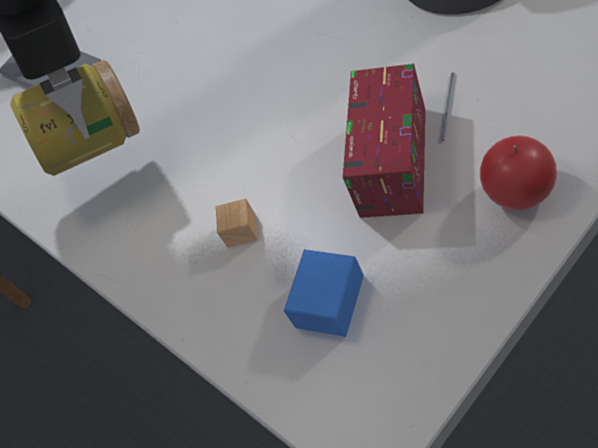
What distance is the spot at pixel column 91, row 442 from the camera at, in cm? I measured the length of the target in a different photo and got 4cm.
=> 168.5
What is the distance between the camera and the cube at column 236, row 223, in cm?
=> 81.4
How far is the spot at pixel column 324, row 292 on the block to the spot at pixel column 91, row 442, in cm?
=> 110.7
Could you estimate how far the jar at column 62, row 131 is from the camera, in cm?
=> 78.3
